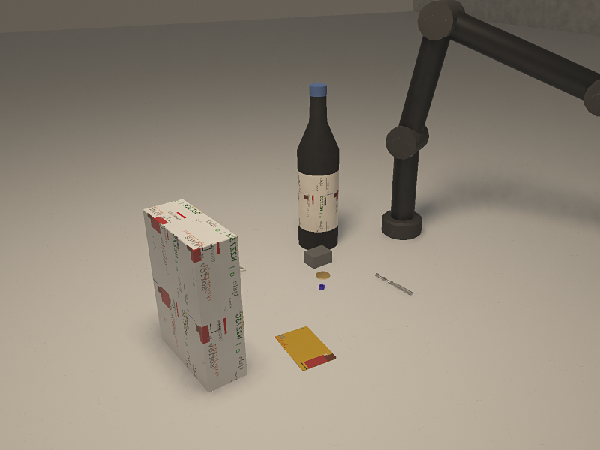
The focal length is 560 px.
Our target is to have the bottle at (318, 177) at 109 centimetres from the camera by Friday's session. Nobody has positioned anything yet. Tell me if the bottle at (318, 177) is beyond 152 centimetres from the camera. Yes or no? no
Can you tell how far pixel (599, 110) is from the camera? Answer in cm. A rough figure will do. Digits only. 88
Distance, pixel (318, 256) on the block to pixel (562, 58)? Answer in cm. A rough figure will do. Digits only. 51
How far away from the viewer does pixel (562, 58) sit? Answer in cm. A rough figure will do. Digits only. 89
